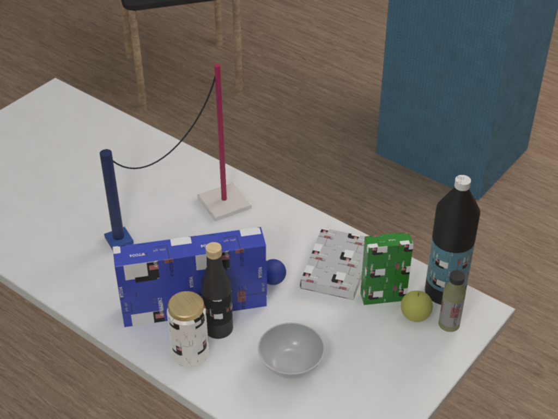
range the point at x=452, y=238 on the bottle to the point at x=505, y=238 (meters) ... 1.29
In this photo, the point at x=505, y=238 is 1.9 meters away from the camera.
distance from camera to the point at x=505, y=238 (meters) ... 1.9
